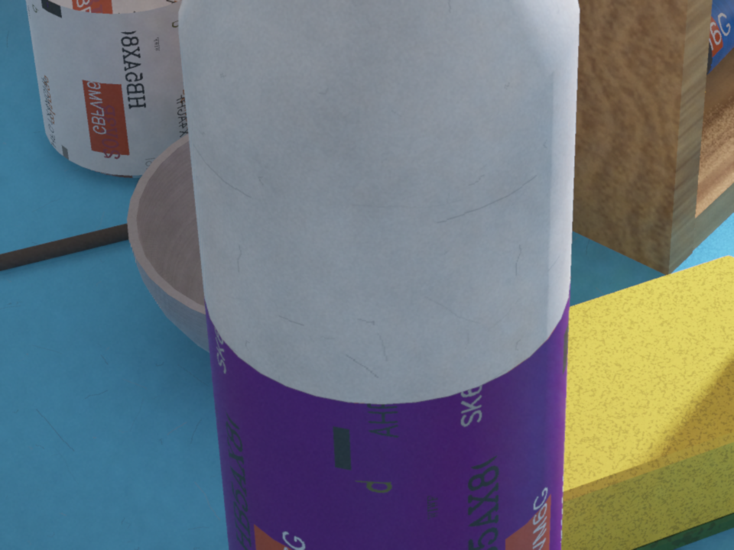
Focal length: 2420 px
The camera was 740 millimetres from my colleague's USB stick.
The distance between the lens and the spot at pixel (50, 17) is 820 millimetres.
